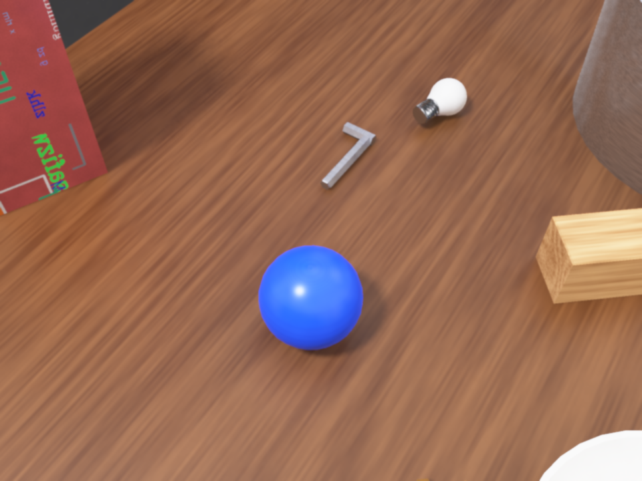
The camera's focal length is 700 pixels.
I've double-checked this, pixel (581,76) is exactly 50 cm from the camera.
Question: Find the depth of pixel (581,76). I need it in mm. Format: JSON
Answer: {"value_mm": 500}

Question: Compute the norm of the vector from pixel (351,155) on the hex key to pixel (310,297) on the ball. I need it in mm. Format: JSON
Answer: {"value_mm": 153}

